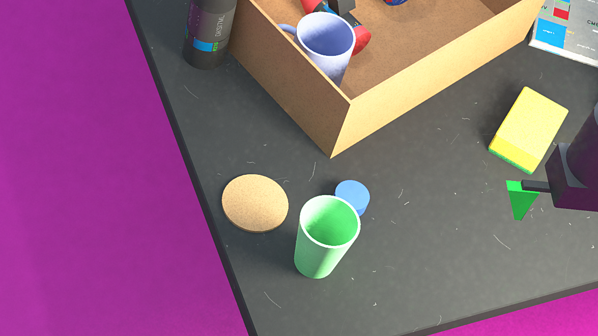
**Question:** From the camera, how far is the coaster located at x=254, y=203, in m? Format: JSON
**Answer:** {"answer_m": 1.38}

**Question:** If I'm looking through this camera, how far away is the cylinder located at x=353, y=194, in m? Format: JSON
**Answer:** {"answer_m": 1.4}

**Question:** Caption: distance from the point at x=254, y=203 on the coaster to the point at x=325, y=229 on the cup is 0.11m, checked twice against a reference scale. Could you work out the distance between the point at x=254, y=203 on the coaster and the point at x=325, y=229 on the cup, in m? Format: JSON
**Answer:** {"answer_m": 0.11}

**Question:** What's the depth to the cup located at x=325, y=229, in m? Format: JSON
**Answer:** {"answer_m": 1.44}

